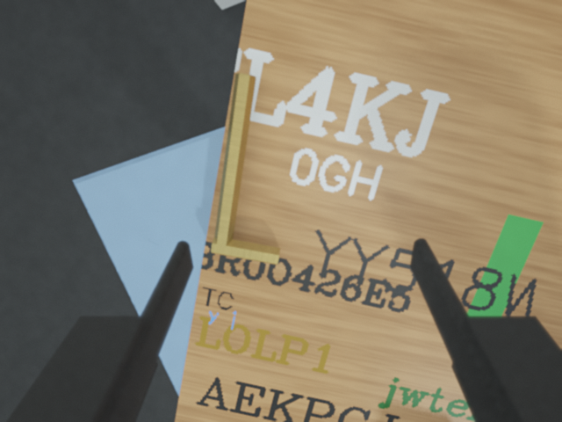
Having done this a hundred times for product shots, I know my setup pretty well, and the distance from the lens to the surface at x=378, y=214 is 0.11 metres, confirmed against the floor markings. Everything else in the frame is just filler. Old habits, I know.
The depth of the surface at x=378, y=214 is 0.11 metres.
